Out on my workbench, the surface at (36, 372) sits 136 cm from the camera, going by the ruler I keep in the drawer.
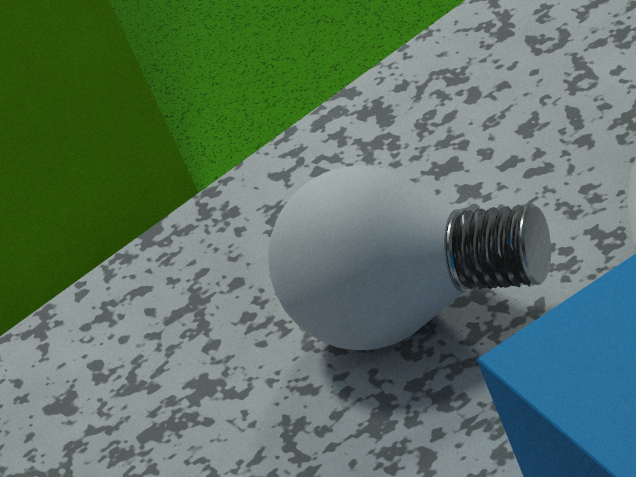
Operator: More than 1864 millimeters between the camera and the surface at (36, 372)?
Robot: no
